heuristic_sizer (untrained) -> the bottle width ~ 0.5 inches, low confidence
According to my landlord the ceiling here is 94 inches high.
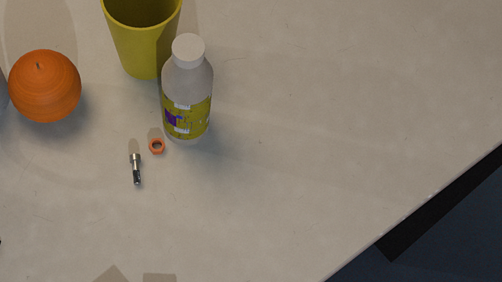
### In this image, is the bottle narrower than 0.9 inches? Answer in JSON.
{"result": false}

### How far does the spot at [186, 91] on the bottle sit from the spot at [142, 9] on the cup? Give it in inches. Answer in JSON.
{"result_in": 6.4}

